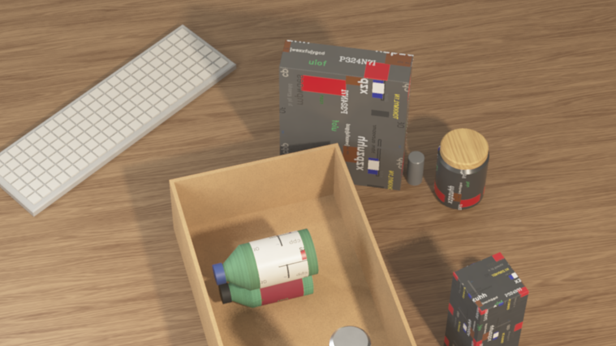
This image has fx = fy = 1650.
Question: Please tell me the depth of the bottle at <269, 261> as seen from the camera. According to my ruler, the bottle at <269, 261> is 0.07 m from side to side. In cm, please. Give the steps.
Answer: True size = 7.0 cm (as stated)
Edge pixels: (259, 239), (270, 285)
Size in the image = √((270 - 259)² + (285 - 239)²) = 47 px
Depth = focal length · true size / size in the image = 1650 · 7.0 / 47 = 245.7 cm
